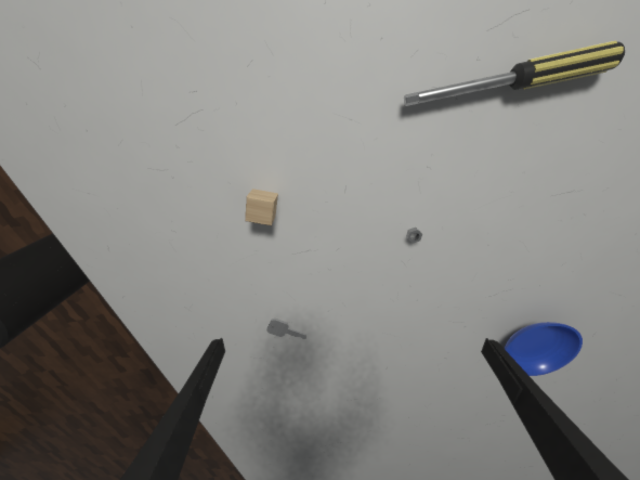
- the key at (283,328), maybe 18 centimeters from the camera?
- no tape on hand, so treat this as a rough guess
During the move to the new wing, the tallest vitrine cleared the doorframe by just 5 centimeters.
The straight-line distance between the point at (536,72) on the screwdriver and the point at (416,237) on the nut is 15.3 centimeters.
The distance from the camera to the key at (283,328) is 32.5 centimeters.
